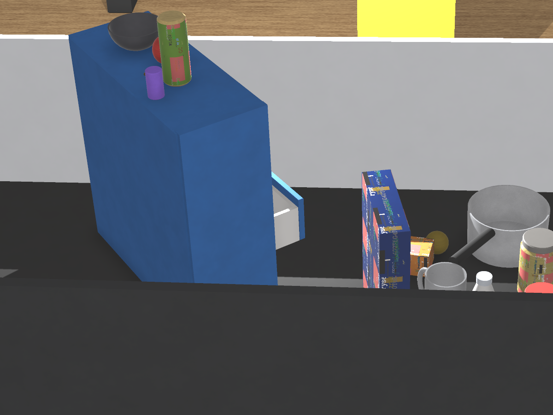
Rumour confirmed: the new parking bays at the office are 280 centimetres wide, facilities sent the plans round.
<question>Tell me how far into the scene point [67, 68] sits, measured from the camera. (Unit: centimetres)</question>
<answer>296 centimetres</answer>
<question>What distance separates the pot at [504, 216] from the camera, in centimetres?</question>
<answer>284 centimetres</answer>
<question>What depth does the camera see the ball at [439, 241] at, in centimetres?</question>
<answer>273 centimetres</answer>
